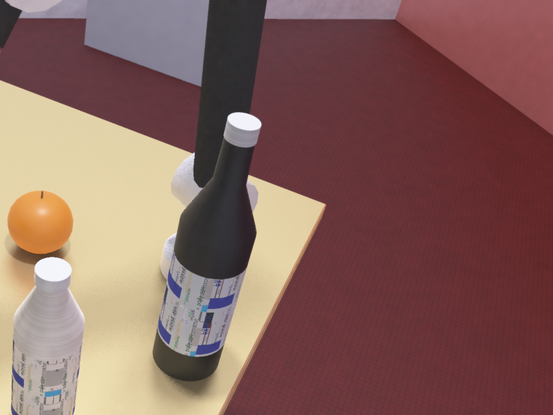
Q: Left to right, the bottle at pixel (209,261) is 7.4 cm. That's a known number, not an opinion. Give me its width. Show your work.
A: Physical size = 7.4 cm (your figure)
So the width is 7.4 cm.
